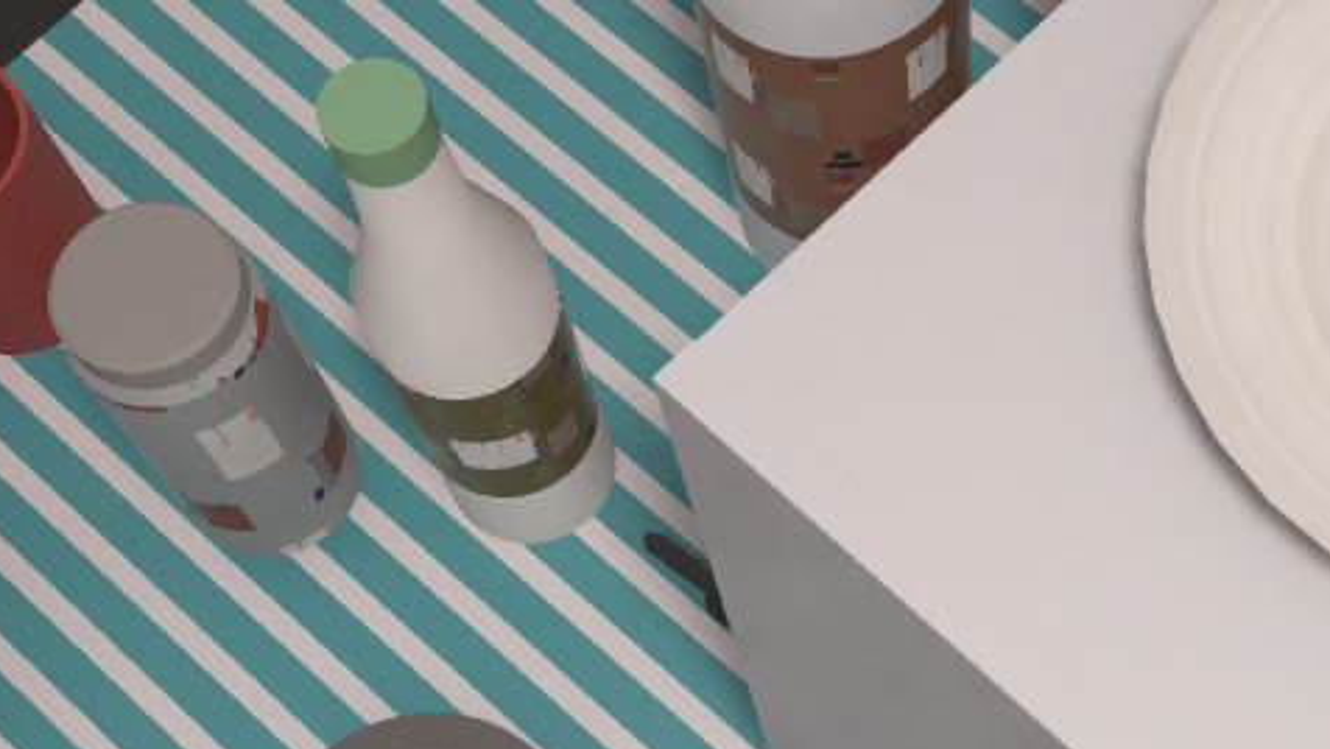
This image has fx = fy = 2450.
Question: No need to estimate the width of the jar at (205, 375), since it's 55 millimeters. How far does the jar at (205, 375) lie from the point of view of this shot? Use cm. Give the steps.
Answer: Physical size ≈ 5.5 cm (as stated)
Edge pixels: (133, 439), (285, 316)
Size in pixels = sqrt((285 - 133)^2 + (439 - 316)^2) = 196 px
Depth = focal length * physical size / size in pixels = 2450 * 5.5 / 196 = 68.8 cm
